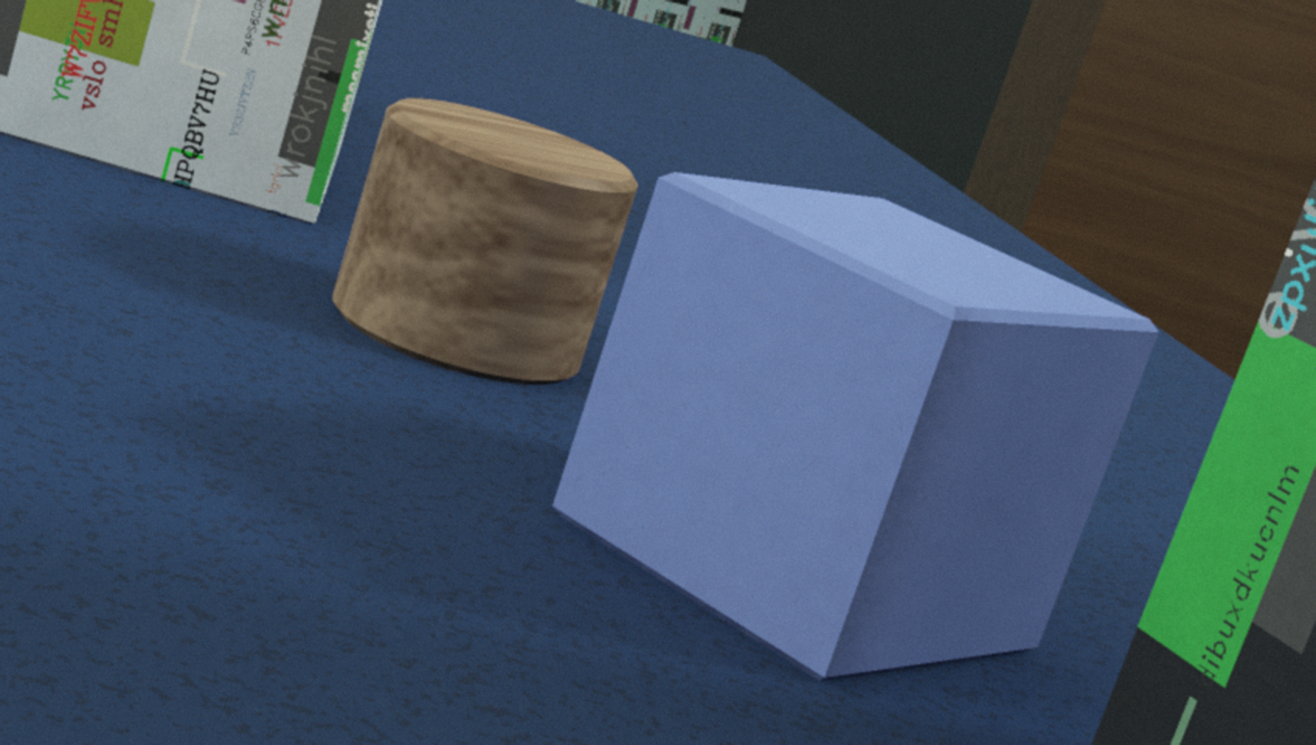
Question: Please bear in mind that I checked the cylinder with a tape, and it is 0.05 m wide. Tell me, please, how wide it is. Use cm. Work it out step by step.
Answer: Physical size = 5.0 cm (from the question)
No estimate is needed, so the answer is 5.0 cm.
